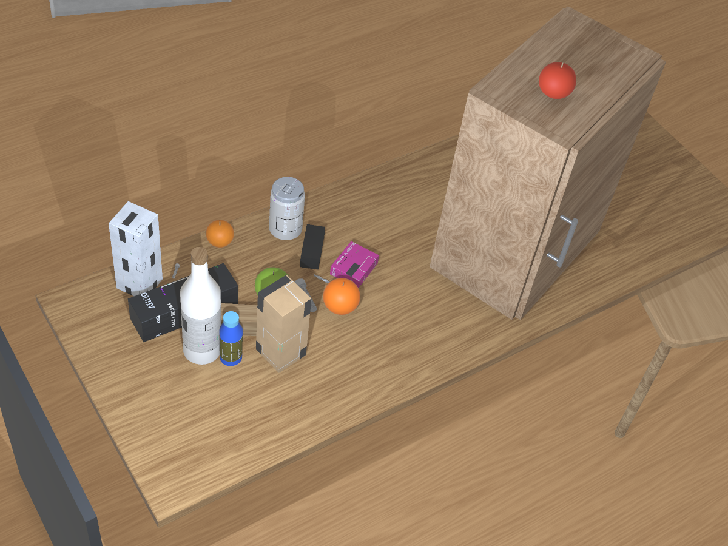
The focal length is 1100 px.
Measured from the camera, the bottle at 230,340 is 7 feet away.
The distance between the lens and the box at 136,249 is 7 feet.
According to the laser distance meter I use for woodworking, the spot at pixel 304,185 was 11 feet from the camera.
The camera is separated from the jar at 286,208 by 7 feet.
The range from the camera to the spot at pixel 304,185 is 11 feet.
